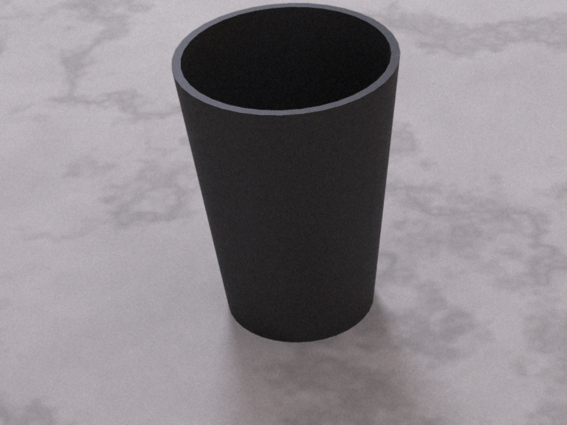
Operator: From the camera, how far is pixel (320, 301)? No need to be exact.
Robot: 0.59 meters.
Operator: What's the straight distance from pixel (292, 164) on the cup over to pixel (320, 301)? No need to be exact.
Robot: 0.06 meters.
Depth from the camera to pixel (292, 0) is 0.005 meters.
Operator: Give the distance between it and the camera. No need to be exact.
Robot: About 0.82 meters, going by the photo. Is 0.005 meters a typo?
